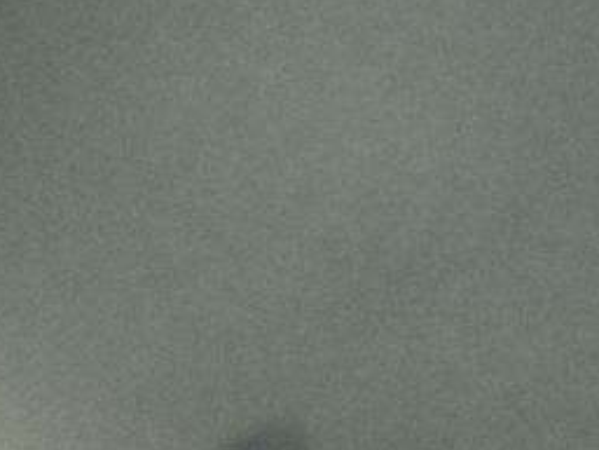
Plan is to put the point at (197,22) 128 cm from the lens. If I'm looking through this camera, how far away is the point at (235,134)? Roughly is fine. The depth is 26 cm.
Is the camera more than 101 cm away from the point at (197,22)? no
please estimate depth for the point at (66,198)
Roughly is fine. The point at (66,198) sits about 25 cm away.
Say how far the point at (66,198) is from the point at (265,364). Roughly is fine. approx 9 cm
